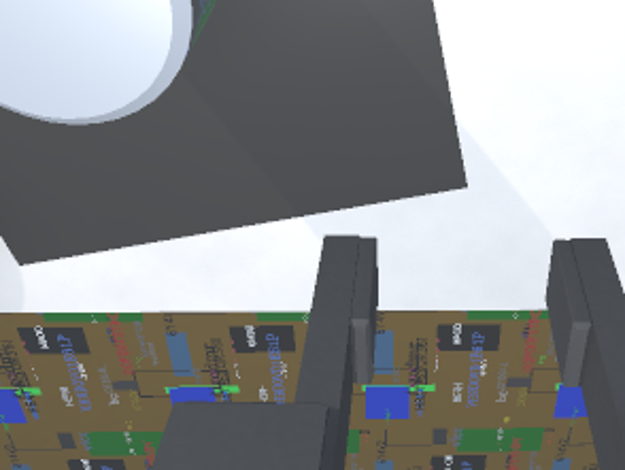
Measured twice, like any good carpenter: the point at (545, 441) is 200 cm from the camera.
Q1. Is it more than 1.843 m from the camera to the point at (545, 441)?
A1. Yes

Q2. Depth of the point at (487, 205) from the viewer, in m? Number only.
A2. 0.445

